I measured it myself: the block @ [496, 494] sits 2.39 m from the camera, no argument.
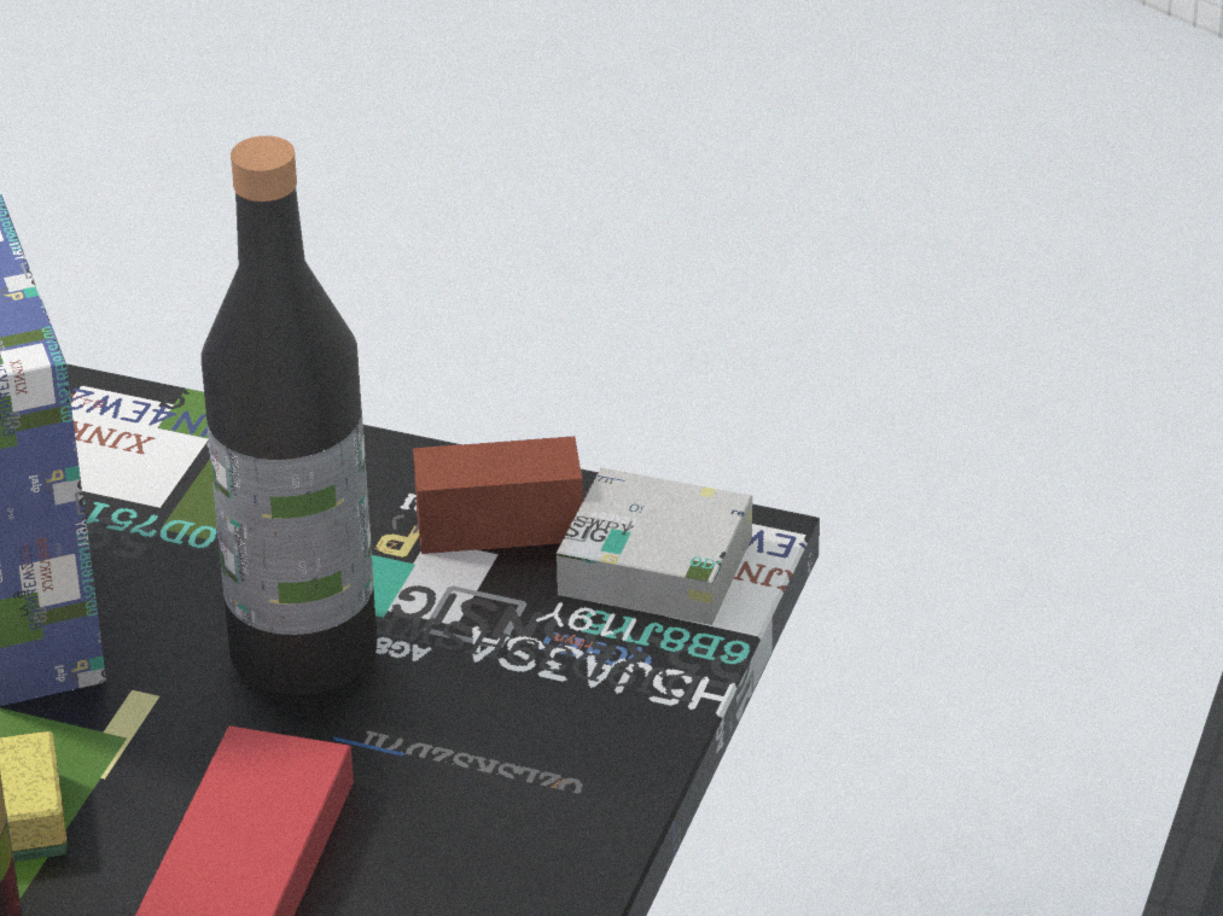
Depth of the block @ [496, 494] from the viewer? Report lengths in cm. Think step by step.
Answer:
Distance = 239.0 cm (as stated)
So the depth is 239.0 cm.
